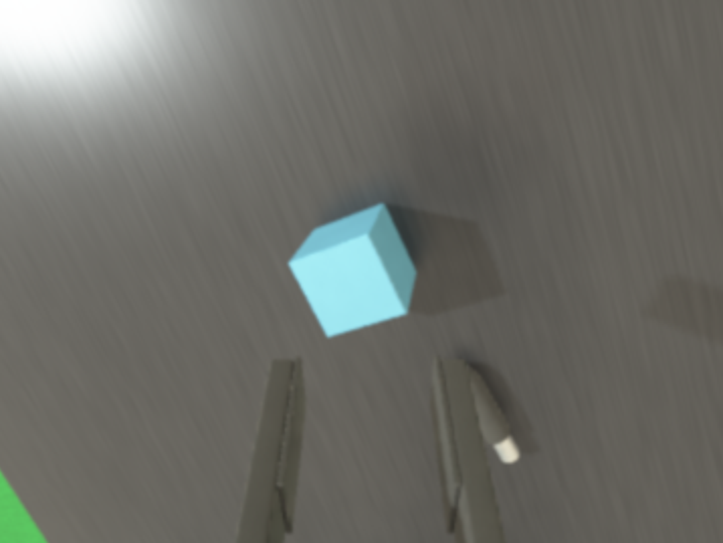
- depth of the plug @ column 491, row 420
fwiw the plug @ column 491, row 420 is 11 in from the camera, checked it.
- 11 in
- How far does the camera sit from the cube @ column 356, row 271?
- 8.8 in
